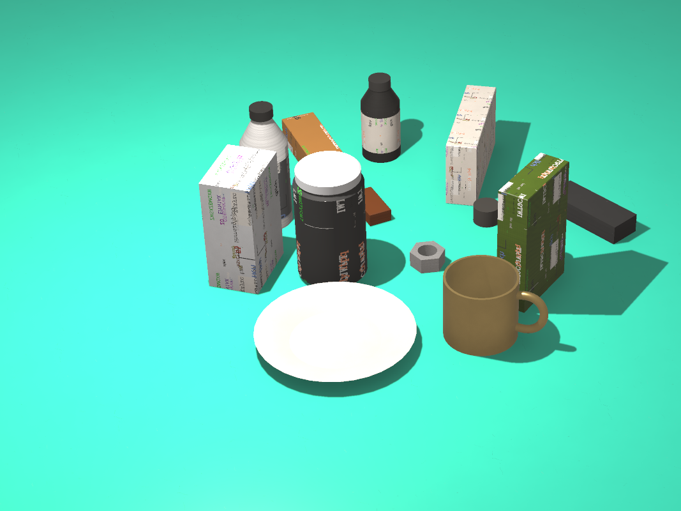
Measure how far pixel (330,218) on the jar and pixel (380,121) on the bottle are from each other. 0.3 m.
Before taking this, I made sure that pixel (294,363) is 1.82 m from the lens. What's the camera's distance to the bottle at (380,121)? 2.13 m.
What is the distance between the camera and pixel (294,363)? 1.82 m.
